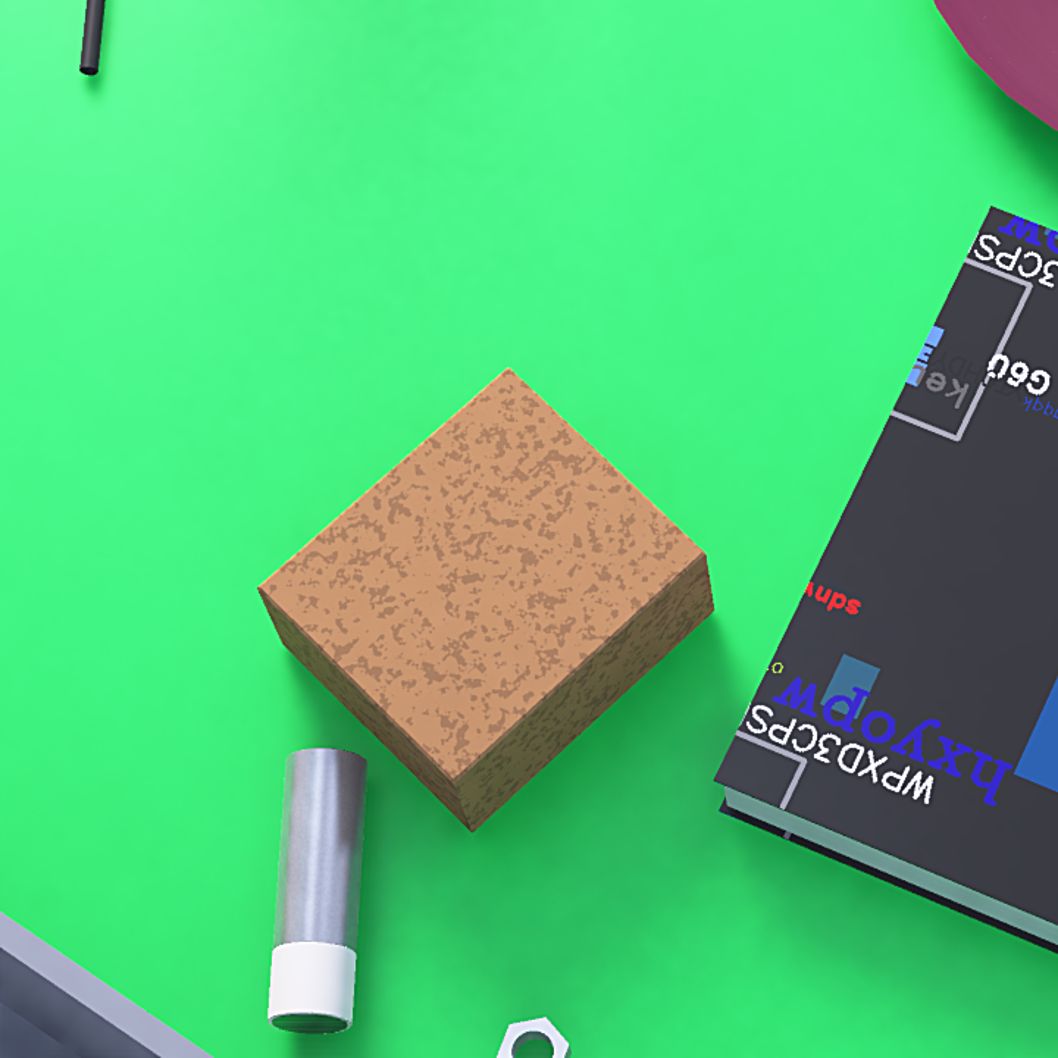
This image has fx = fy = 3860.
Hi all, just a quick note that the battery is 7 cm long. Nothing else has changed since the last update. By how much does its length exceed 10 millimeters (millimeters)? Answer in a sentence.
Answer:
That would be 60 millimeters.
